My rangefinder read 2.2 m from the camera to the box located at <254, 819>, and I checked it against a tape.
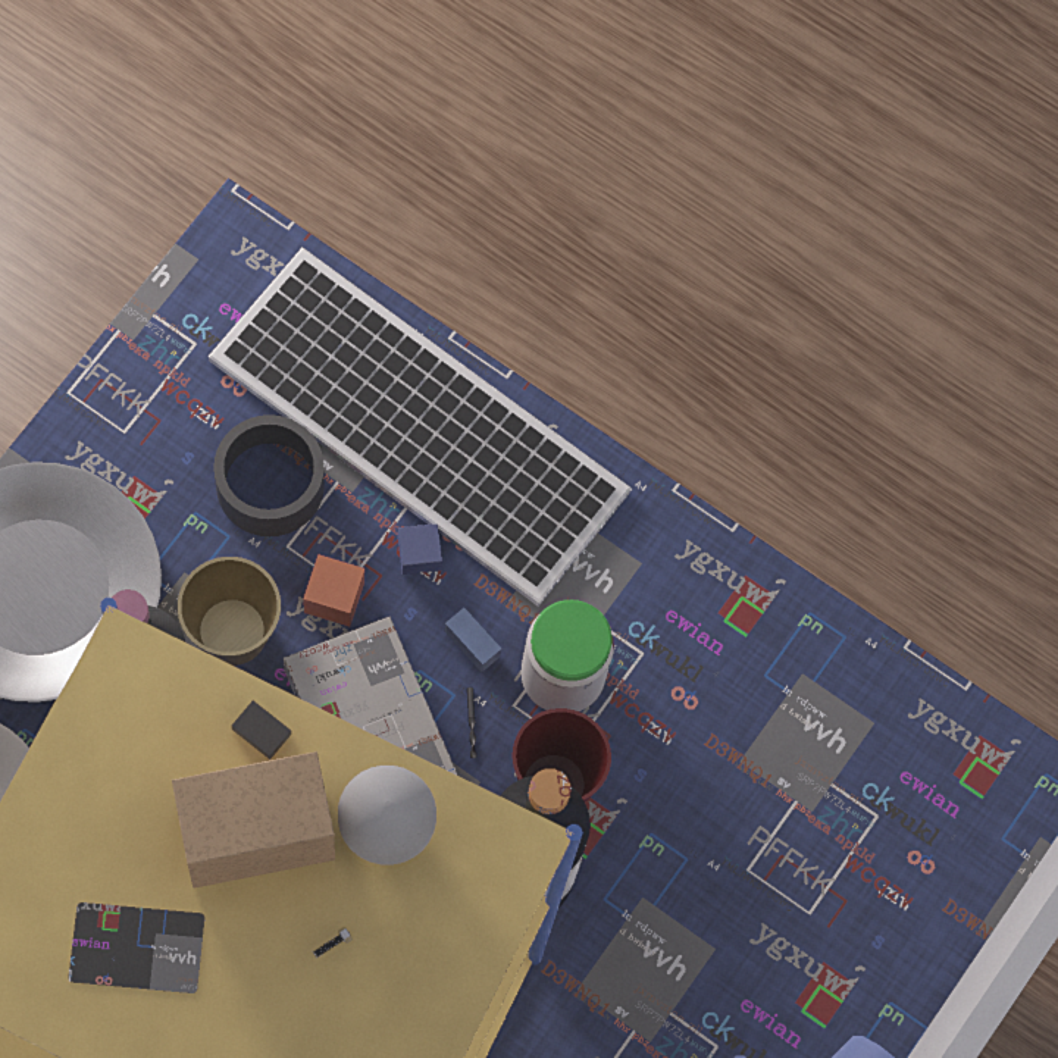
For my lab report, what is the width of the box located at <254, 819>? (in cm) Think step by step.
Depth ≈ 220.0 cm (from the question)
Opposite edges: (183, 833), (327, 805)
Size in pixels = √((327 - 183)² + (833 - 805)²) = 147 px
Focal length ≈ 3130 px
Real size = depth · size in pixels / focal length = 220.0 · 147 / 3130 = 10.3 cm
